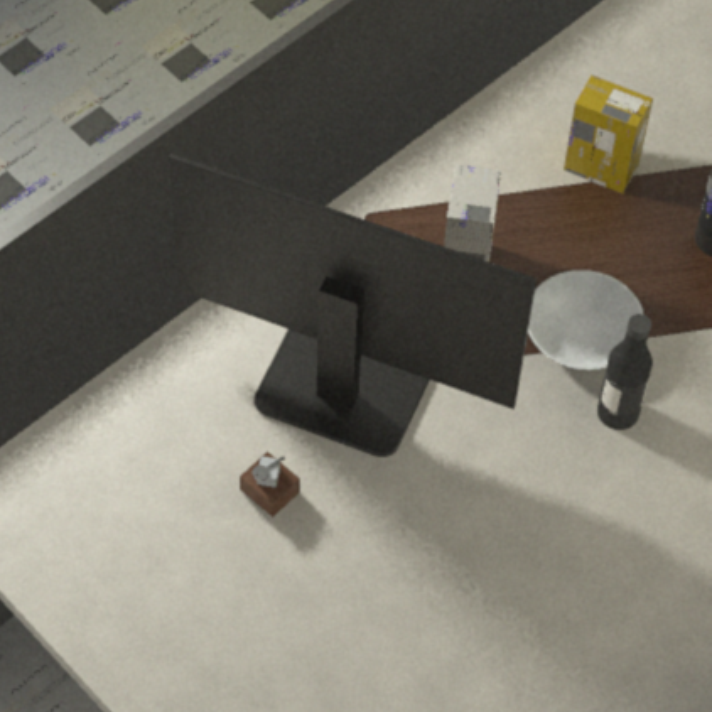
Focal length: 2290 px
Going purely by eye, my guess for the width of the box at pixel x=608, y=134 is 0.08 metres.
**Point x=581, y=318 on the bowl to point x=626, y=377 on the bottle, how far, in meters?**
I get 0.23 metres.

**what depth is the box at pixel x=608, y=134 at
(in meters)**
That's 3.34 metres.

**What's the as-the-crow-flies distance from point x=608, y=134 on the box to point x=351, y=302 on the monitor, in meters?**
Around 0.57 metres.

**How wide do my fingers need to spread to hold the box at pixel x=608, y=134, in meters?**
0.11 metres or so.

